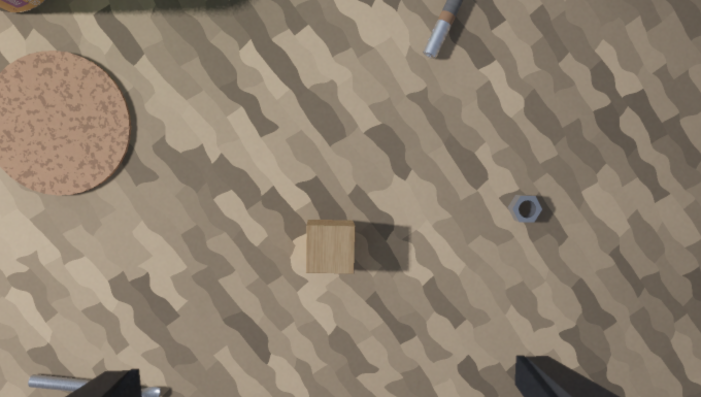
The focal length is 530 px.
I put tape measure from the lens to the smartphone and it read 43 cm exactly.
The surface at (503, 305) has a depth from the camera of 40 cm.
